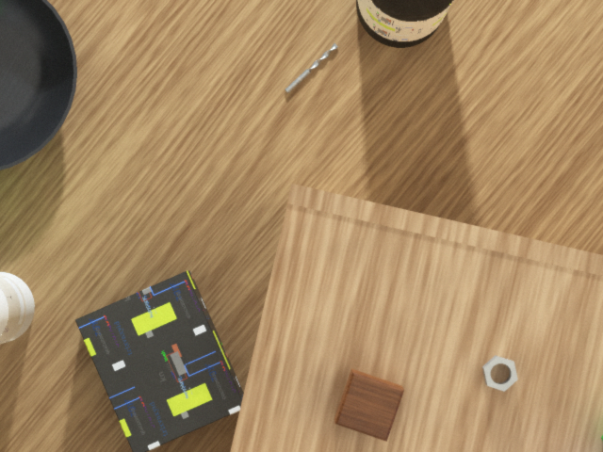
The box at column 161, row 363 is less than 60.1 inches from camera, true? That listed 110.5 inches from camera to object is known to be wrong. yes
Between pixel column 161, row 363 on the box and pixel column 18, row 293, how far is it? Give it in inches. ~5.1 inches
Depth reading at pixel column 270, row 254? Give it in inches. ~52.6 inches
